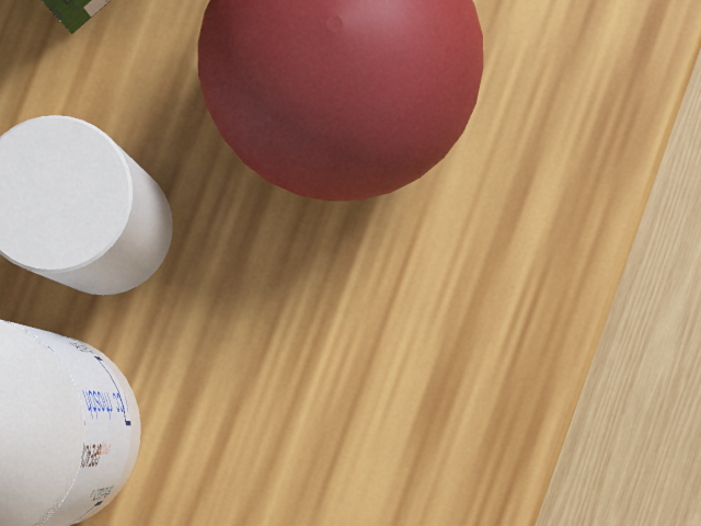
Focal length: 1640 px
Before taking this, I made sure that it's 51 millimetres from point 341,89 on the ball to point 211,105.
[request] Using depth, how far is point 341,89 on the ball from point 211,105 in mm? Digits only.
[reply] 51
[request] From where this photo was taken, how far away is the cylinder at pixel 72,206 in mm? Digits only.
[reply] 491
